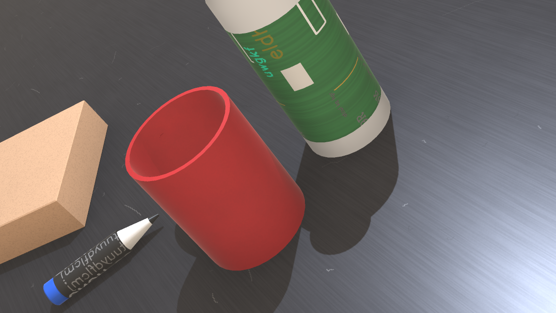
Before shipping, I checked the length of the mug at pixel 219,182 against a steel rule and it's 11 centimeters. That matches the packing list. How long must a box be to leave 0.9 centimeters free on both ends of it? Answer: 12.8 centimeters.
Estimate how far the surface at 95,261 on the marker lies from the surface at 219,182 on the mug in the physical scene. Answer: 14.7 centimeters.
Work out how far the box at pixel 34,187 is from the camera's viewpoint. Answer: 57.2 centimeters.
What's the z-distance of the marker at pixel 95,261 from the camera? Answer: 50 centimeters.
